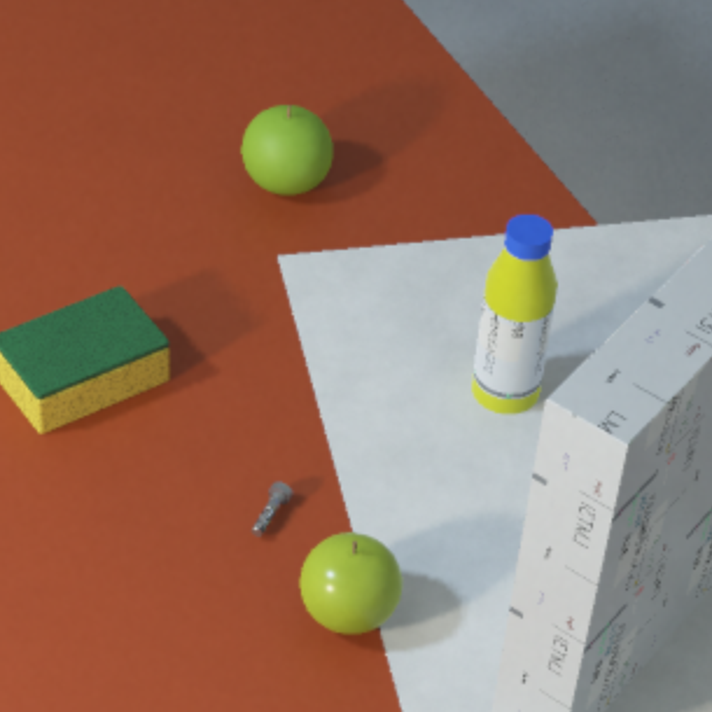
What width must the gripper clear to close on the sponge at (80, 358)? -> 0.07 m
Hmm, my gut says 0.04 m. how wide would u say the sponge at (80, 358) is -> 0.07 m
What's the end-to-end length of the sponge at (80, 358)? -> 0.11 m
